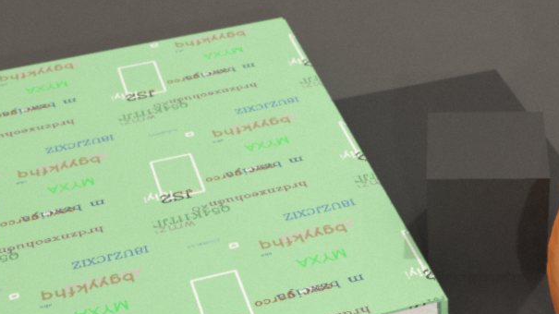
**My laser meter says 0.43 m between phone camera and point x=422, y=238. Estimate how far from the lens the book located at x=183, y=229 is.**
roughly 0.419 m

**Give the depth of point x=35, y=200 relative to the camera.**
roughly 0.438 m

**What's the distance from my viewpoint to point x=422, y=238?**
0.43 m

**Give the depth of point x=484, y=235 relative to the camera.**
roughly 0.404 m

